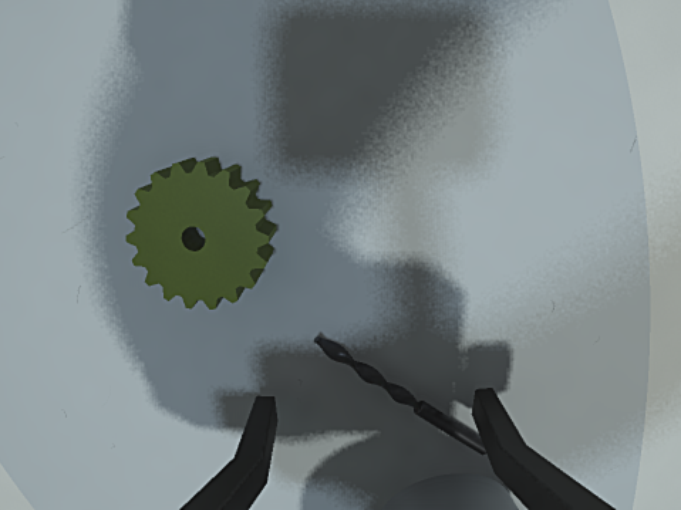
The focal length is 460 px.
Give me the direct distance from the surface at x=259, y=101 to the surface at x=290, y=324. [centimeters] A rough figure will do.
~7 centimetres
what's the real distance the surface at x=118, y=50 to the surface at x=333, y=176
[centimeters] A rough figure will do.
~8 centimetres
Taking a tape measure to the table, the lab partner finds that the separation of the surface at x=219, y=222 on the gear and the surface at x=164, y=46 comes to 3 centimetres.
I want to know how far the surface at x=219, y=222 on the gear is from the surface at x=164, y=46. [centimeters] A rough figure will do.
3 centimetres
